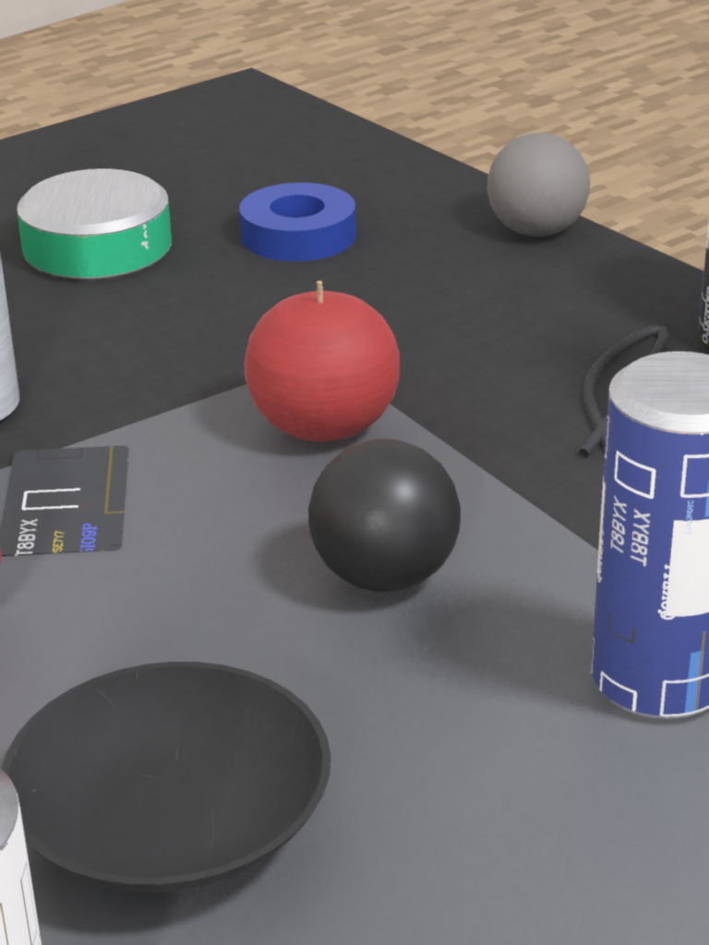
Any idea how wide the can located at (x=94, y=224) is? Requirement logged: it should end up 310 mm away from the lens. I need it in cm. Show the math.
Distance from the camera ≈ 102.4 cm
Edges: (20, 231), (169, 219)
Apparent span = √((169 - 20)² + (231 - 219)²) = 149 px
Focal length ≈ 1820 px
True span = distance from the camera × apparent span / focal length = 102.4 × 149 / 1820 = 8.4 cm
